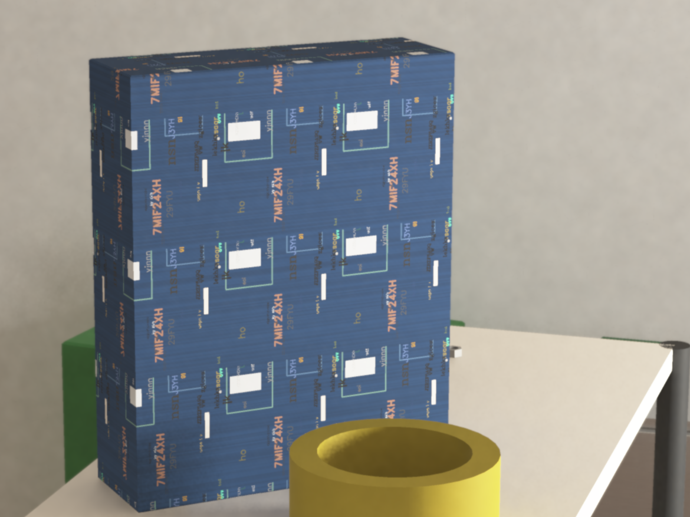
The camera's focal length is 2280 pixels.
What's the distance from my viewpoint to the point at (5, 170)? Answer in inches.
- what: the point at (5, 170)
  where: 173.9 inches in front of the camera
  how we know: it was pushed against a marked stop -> 173.9 inches
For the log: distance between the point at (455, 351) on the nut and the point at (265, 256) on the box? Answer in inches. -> 13.1 inches
